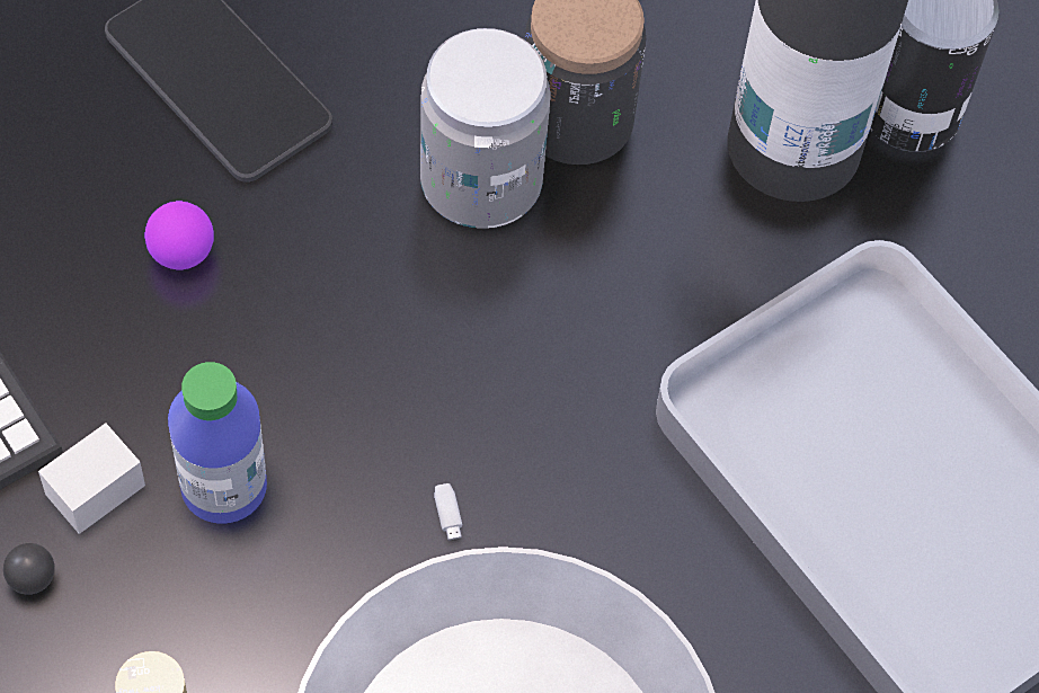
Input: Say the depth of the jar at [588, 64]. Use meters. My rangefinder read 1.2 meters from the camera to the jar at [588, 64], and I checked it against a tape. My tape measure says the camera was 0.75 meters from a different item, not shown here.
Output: 1.2 meters.
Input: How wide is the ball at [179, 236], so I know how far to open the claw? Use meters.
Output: 0.03 meters.
